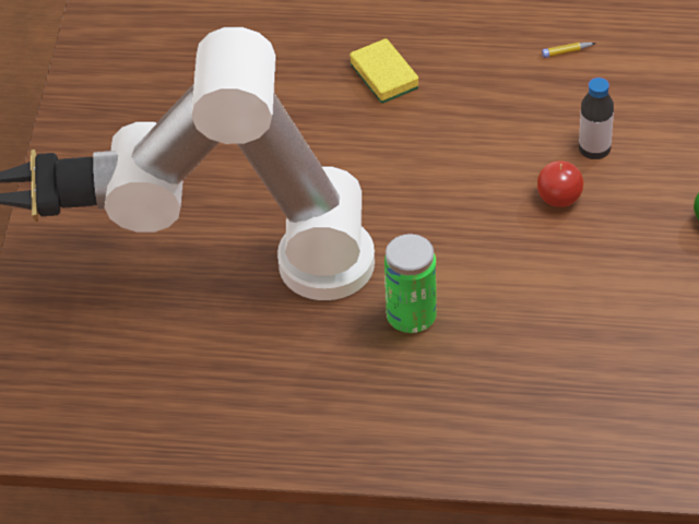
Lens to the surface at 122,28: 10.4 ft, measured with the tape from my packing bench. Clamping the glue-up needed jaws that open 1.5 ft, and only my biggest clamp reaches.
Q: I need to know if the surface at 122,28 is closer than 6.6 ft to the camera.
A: No
